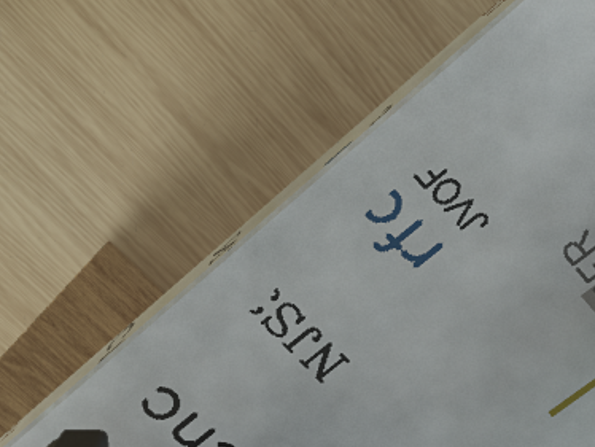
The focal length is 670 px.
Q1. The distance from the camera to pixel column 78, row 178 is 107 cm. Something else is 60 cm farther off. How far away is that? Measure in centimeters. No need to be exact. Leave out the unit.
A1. 167

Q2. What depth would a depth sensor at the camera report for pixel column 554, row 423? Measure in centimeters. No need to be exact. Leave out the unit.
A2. 32

